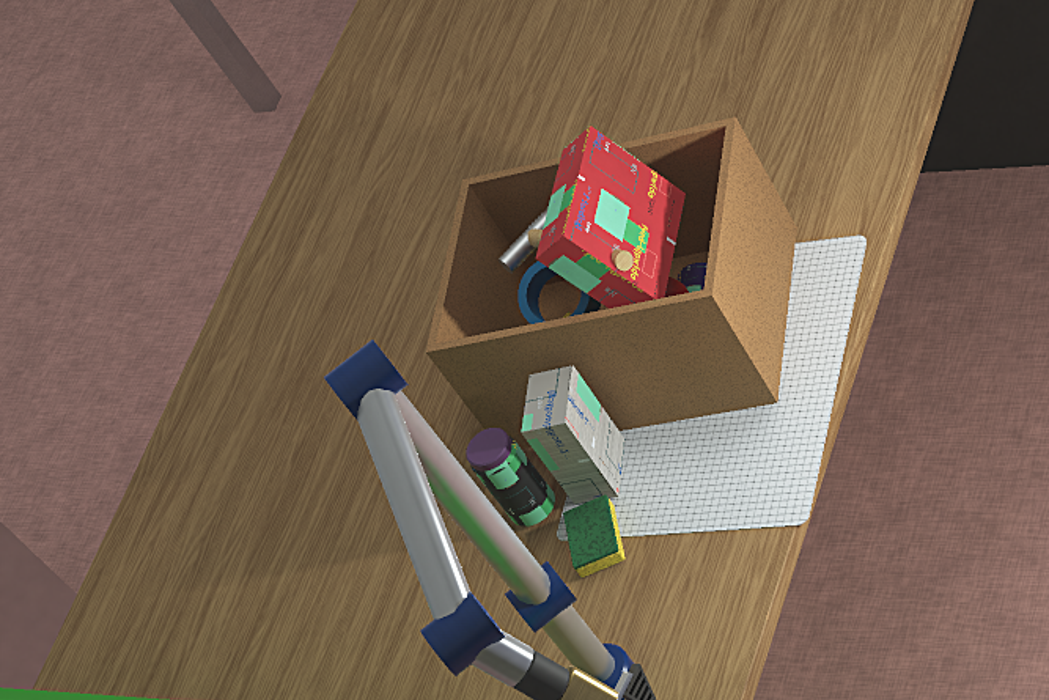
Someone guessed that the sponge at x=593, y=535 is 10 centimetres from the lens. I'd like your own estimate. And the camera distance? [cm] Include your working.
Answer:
Physical size: about 6.9 cm
Edge pixels: (568, 541), (618, 531)
Size in pixels = sqrt((618 - 568)^2 + (541 - 531)^2) = 51 px
Focal length: about 2480 px
Depth = focal length * physical size / size in pixels = 2480 * 6.9 / 51 = 335.5 cm
